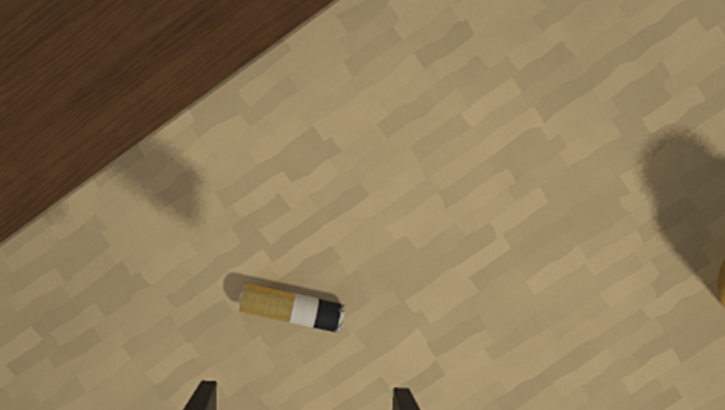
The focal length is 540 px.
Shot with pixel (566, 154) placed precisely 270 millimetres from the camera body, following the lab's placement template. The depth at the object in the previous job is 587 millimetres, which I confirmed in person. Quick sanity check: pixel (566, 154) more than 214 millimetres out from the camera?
yes
